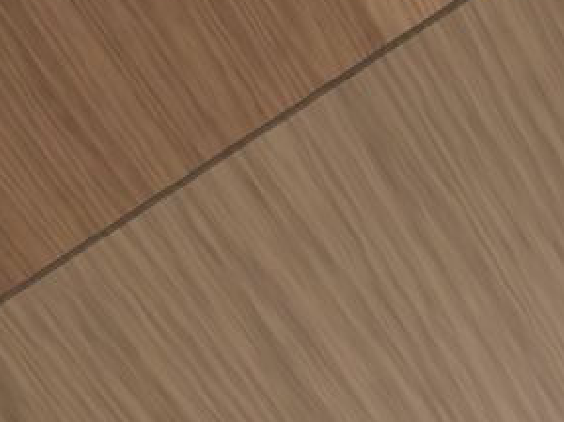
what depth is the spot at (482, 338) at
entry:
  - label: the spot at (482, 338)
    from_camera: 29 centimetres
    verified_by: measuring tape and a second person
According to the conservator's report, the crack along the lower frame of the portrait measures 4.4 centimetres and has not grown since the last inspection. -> 29 centimetres
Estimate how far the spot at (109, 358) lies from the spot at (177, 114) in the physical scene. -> 85.5 centimetres
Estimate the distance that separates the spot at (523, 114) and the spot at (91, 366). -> 19.8 centimetres
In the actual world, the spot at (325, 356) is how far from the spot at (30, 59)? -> 94.3 centimetres
